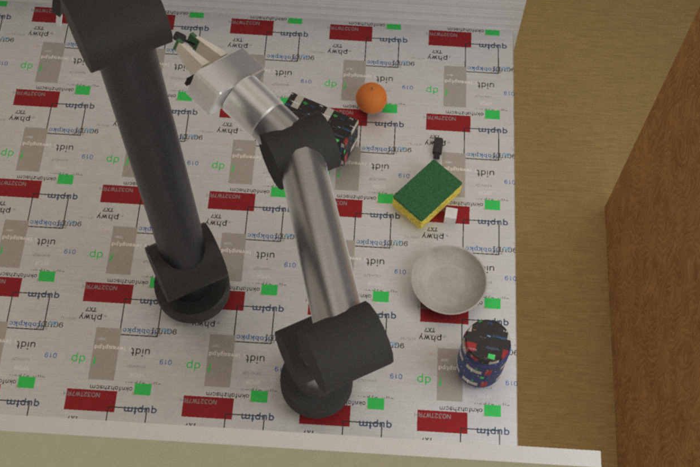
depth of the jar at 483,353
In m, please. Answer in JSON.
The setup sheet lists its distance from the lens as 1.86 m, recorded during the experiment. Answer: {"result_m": 1.86}
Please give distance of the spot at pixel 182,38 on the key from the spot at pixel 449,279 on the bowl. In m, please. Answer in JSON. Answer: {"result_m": 0.64}
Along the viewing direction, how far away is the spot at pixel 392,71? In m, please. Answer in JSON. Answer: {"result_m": 2.26}
